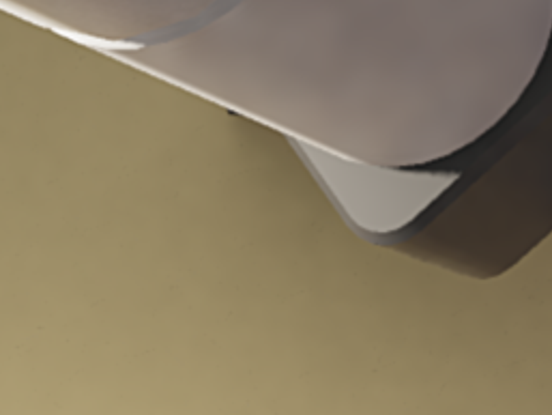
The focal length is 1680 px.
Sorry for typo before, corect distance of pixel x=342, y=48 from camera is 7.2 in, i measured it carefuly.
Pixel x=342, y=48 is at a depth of 7.2 in.
